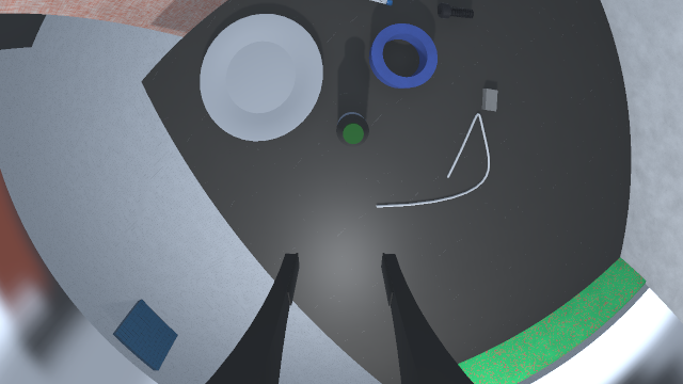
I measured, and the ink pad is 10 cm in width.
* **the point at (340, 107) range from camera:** 45 cm
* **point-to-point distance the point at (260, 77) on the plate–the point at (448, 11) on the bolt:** 37 cm
